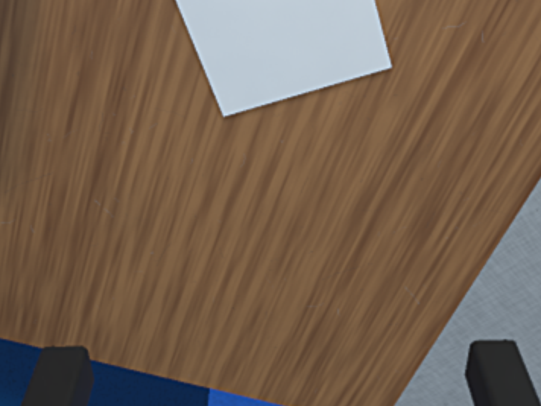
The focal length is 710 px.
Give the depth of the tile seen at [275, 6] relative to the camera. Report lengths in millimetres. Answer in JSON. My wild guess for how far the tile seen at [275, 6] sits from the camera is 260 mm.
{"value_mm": 357}
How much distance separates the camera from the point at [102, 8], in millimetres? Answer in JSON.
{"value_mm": 364}
